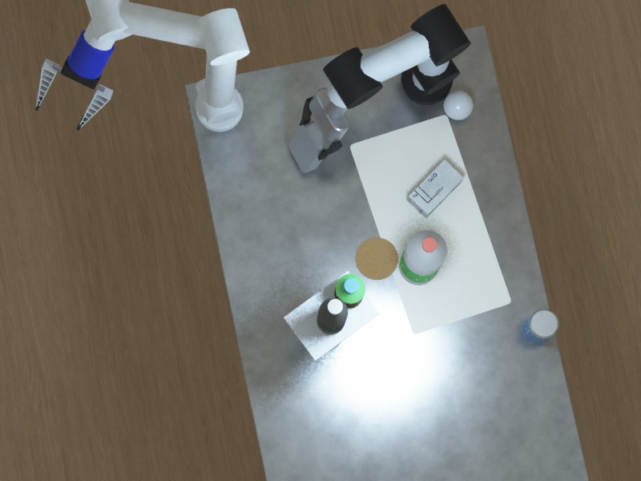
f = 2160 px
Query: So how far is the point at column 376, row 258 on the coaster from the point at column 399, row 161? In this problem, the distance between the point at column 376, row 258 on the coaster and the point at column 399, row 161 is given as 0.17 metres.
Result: 0.17 metres.
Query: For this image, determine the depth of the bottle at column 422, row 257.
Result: About 3.4 metres.
